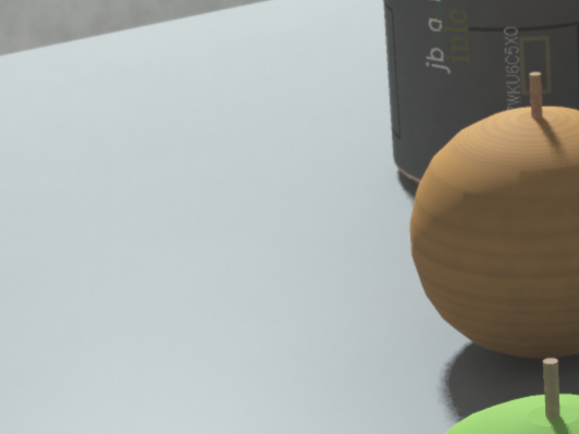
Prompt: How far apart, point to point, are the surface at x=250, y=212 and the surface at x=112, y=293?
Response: 6.1 centimeters

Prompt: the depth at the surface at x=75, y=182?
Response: 77.4 centimeters

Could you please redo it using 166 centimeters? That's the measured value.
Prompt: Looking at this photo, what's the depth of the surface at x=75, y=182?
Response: 166 centimeters

